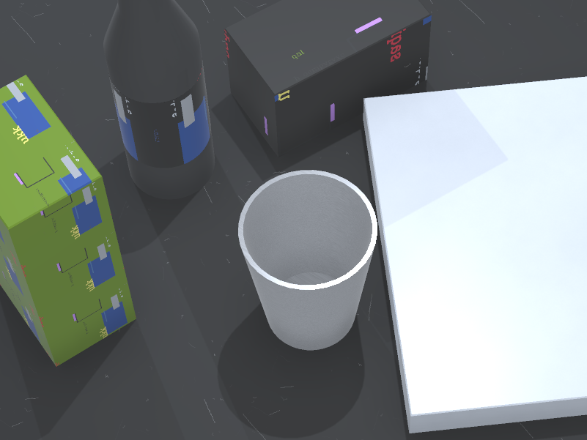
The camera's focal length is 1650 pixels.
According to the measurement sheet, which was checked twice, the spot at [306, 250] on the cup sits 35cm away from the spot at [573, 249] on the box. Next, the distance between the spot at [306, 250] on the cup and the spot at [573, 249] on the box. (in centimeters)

35

